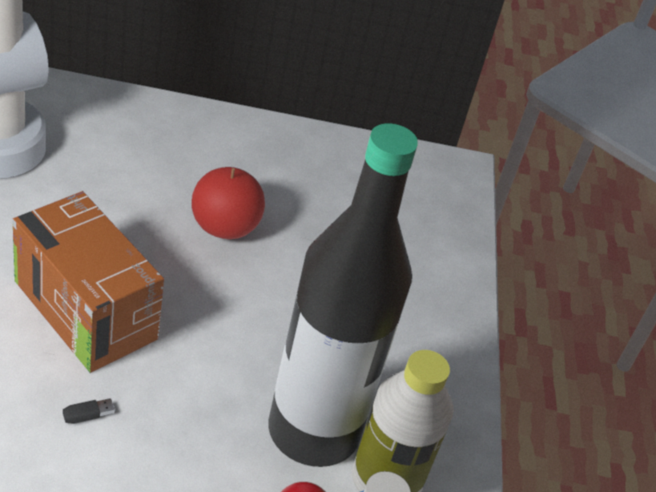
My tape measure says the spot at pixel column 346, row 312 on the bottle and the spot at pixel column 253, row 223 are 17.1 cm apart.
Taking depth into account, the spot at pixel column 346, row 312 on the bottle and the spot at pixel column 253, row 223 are 17.1 cm apart.
